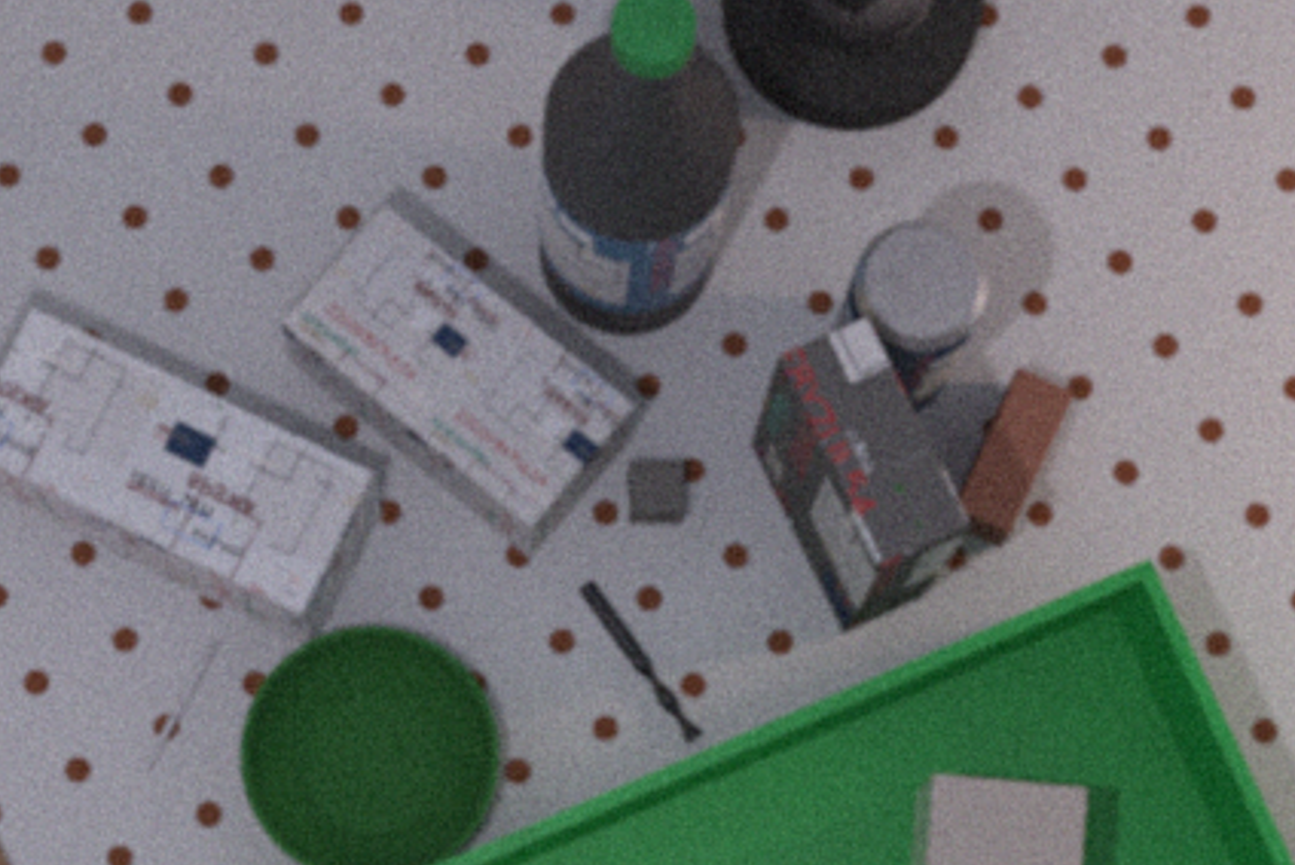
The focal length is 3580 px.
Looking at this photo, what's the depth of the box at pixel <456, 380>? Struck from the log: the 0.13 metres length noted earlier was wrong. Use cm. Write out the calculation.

True size ~ 14.0 cm
Endpoints: (326, 272), (589, 487)
Apparent size = sqrt((589 - 326)**2 + (487 - 272)**2) = 340 px
Depth = focal length * true size / apparent size = 3580 * 14.0 / 340 = 147.4 cm
